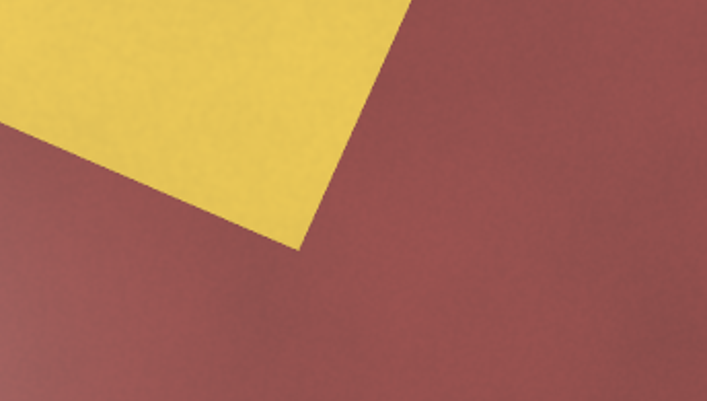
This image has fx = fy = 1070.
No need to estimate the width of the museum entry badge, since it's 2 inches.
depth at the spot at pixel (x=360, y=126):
5 inches
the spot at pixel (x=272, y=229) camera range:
3 inches
